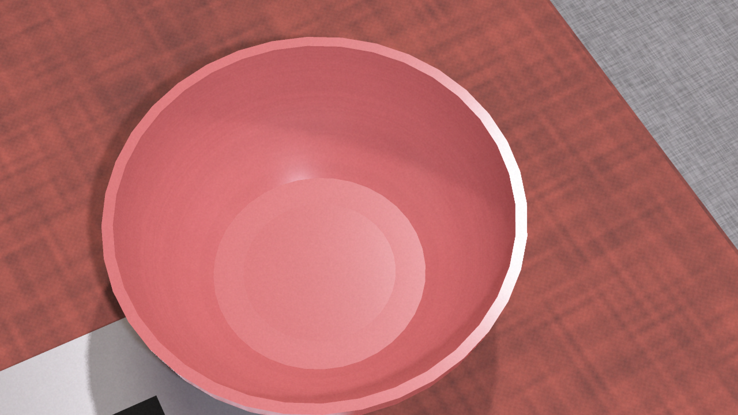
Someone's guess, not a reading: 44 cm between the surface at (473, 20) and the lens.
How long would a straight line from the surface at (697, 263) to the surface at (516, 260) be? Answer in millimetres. I get 71 mm.
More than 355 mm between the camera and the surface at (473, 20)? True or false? True
